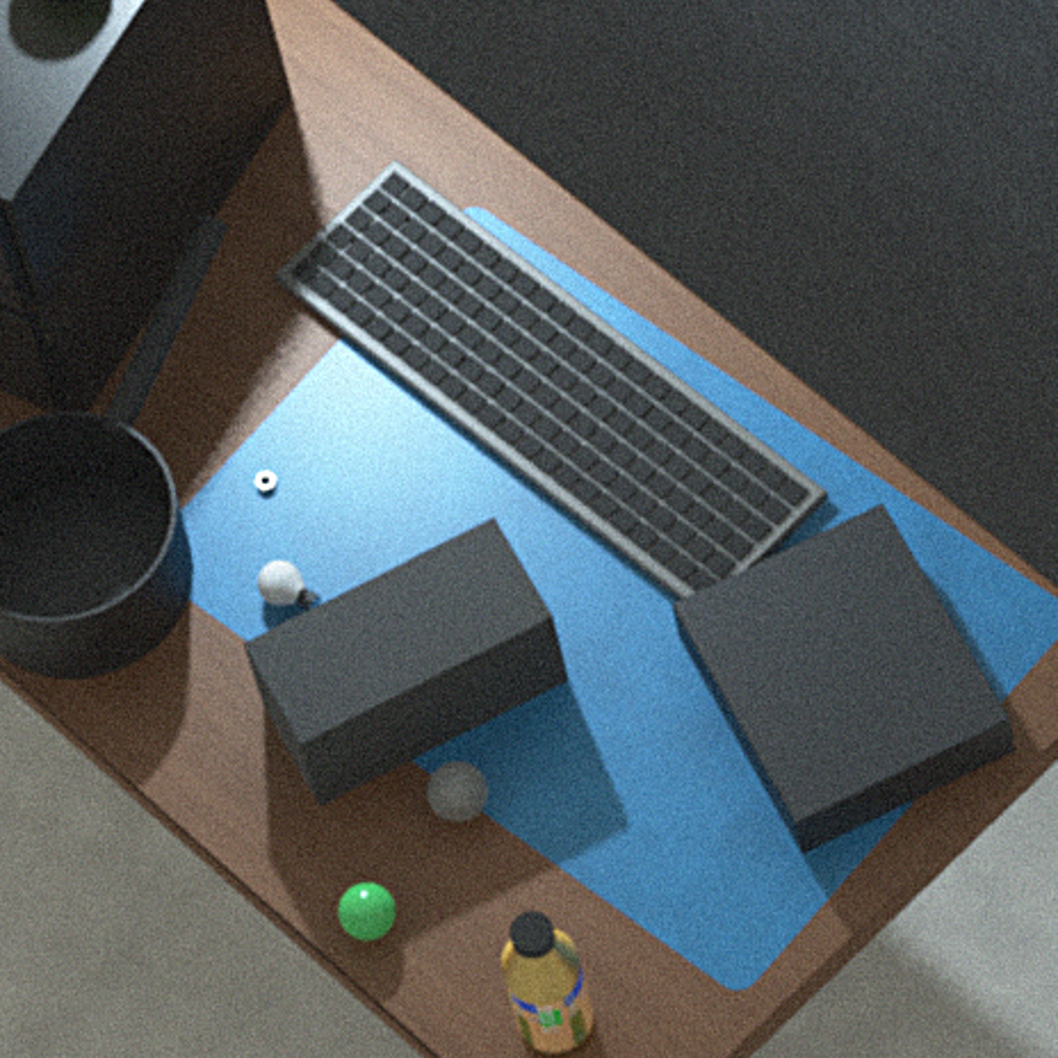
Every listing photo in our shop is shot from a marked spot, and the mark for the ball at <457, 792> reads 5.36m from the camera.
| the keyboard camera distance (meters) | 5.54 |
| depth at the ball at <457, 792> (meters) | 5.36 |
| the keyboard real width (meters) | 0.13 |
